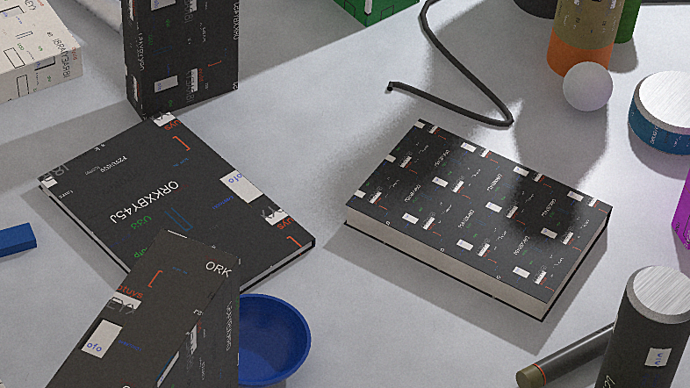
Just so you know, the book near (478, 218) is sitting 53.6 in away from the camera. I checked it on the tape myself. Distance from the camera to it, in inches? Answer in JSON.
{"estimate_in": 53.6}
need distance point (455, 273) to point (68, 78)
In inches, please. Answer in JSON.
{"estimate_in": 18.3}
